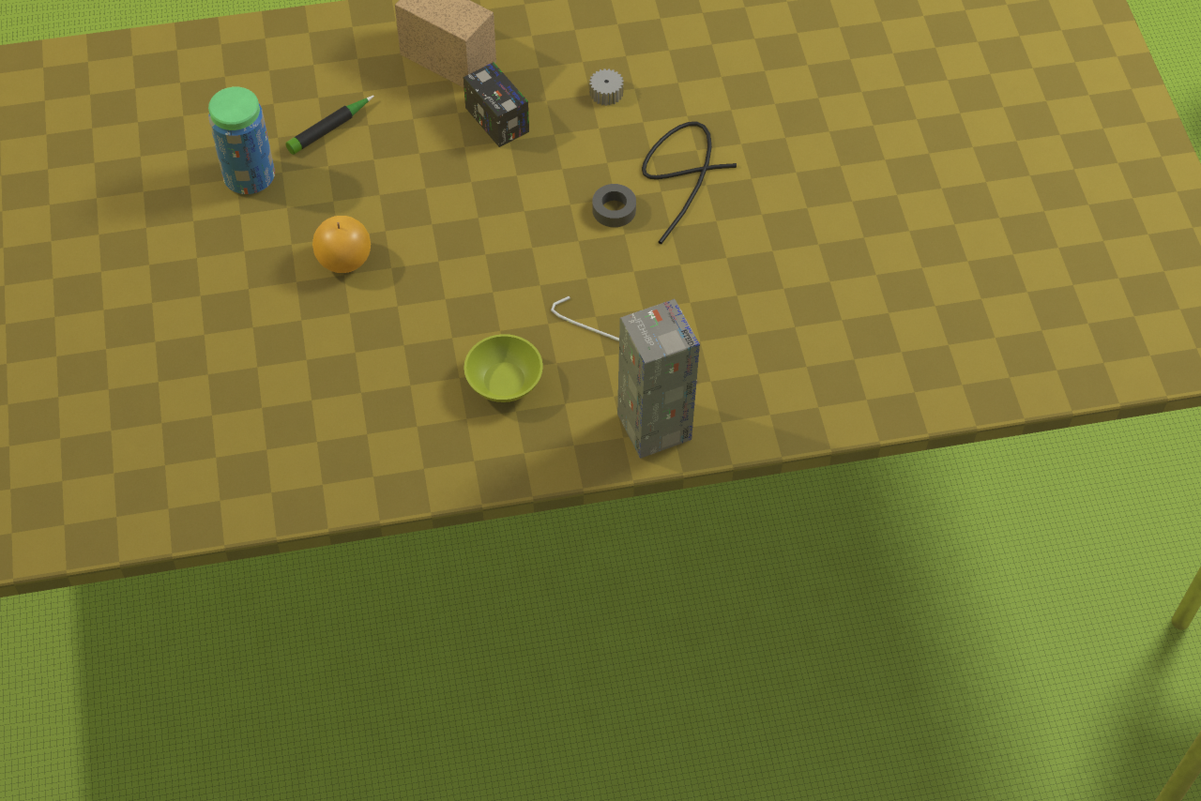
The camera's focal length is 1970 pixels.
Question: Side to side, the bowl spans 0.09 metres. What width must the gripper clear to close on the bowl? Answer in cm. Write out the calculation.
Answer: Actual size = 9.0 cm (as stated)
There's nothing to calculate: the width is 9.0 cm.
